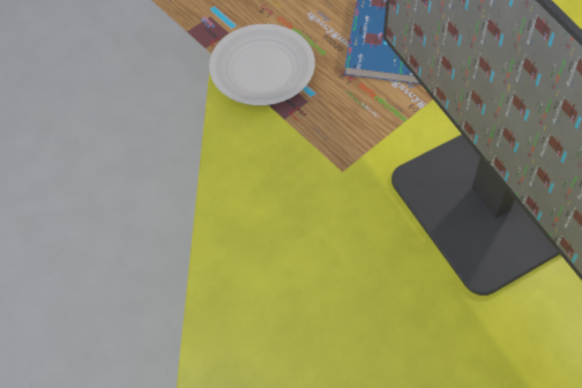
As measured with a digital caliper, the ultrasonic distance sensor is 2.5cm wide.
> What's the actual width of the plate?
16.1cm or so.
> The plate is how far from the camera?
That's 131cm.
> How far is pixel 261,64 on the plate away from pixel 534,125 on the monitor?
It comes to 50.7cm.
